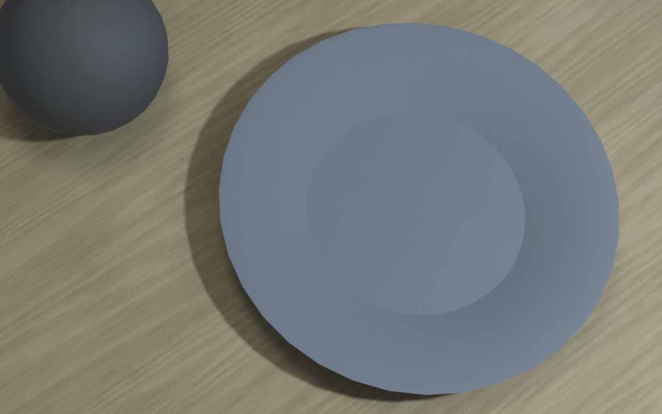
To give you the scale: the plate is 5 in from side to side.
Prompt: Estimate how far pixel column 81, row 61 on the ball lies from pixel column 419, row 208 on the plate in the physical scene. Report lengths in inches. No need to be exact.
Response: It comes to 5 in.

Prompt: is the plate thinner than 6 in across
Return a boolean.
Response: true

